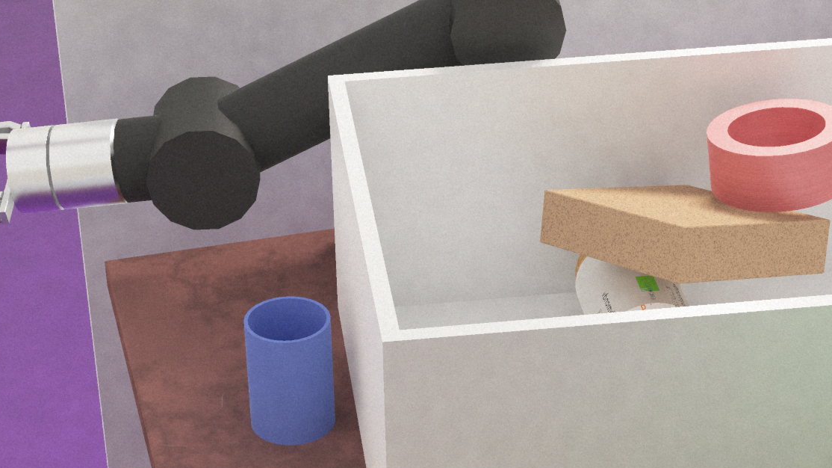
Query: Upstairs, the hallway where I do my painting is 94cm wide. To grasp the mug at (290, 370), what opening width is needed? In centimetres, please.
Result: 7cm
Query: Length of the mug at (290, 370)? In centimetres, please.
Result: 12cm
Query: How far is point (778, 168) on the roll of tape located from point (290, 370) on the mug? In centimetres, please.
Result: 40cm
